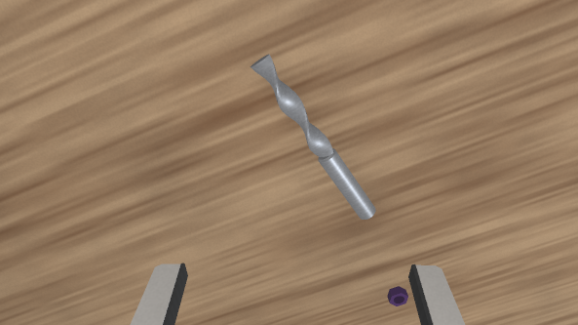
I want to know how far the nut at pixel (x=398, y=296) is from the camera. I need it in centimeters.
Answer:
Roughly 21.2 cm from the viewpoint.
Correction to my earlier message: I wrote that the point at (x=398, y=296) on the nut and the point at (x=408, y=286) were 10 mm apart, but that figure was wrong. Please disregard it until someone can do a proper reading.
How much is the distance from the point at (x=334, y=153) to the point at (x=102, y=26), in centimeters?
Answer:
Close to 10 cm.
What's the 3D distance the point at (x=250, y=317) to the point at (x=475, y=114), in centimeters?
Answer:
~16 cm
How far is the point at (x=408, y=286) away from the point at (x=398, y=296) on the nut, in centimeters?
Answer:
They're about 0.9 cm apart.
